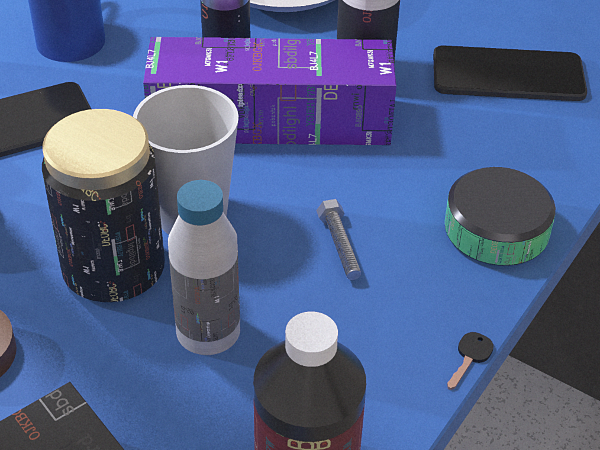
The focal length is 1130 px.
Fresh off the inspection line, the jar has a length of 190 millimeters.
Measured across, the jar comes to 101 millimeters.
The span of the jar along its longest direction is 190 millimeters.
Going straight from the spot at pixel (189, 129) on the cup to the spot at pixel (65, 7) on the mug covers 280 millimeters.
